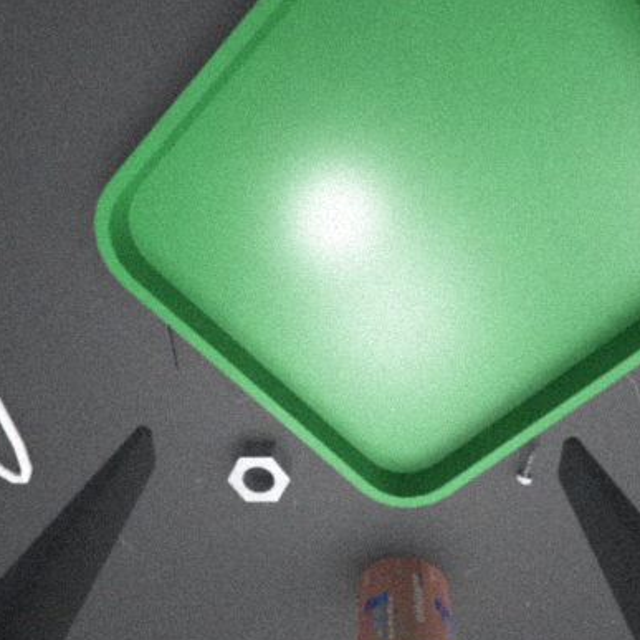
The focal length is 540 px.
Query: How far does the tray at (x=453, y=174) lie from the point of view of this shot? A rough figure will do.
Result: 31 centimeters
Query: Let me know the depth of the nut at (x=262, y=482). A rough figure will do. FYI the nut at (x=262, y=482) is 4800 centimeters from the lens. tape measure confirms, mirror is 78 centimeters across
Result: That 4800 centimeters doesn't fit this picture. I'd estimate 40 centimeters.
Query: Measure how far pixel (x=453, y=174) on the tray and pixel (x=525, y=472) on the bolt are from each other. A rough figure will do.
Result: 22 centimeters
